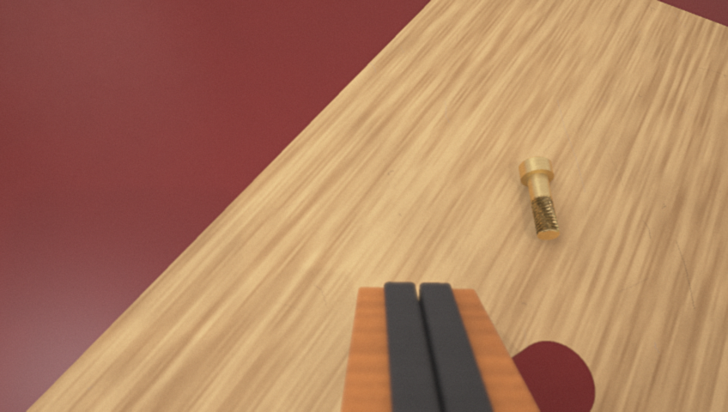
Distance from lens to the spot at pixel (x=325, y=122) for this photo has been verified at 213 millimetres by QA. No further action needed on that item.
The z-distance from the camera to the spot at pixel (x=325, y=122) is 213 millimetres.
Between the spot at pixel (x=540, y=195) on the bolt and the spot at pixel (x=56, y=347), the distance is 190 millimetres.
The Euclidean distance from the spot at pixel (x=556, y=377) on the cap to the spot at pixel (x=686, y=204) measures 123 millimetres.
